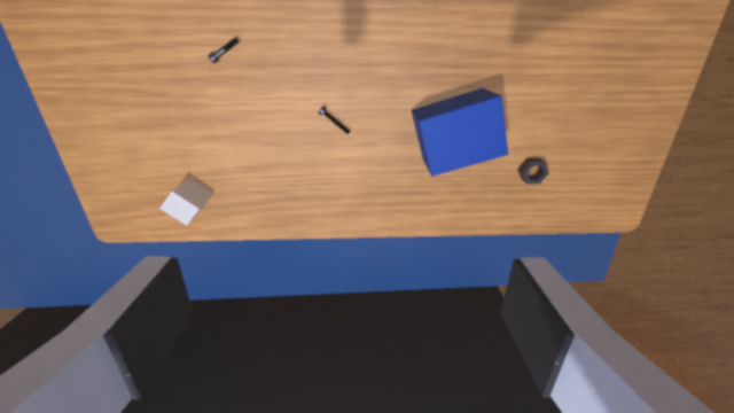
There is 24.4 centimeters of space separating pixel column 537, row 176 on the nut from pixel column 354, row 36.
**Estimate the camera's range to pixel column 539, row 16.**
30.8 centimeters from the camera.

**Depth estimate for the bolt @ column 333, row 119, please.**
Depth: 34.1 centimeters.

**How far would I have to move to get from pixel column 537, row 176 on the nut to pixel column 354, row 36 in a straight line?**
24.4 centimeters

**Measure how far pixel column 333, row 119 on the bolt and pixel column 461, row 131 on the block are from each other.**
Straight line: 12.8 centimeters.

